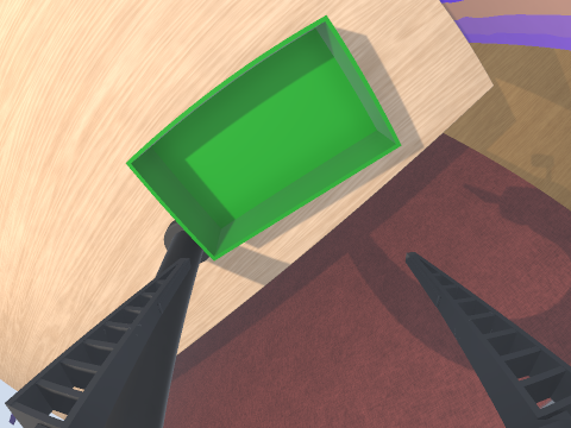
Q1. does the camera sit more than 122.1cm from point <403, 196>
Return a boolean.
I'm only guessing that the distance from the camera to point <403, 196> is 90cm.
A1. False

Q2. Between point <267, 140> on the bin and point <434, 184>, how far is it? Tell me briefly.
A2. Around 62.8cm.

